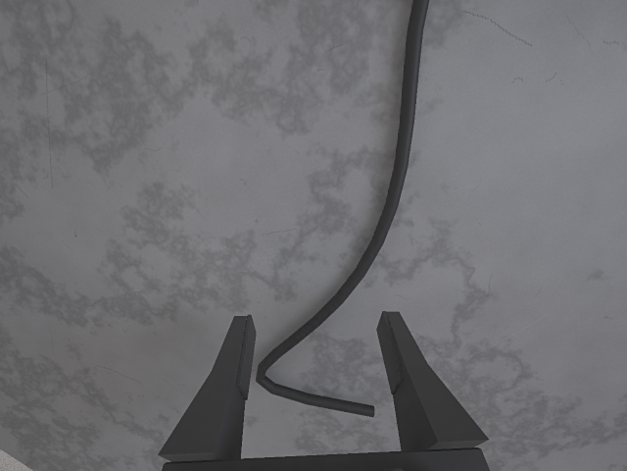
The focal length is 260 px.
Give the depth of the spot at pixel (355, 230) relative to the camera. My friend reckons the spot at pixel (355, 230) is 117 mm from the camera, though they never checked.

134 mm.

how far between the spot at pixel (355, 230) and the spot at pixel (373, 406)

Just about 117 mm.

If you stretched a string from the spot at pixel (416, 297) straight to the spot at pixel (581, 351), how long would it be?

Roughly 97 mm.

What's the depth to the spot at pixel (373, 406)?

I'd say 166 mm.

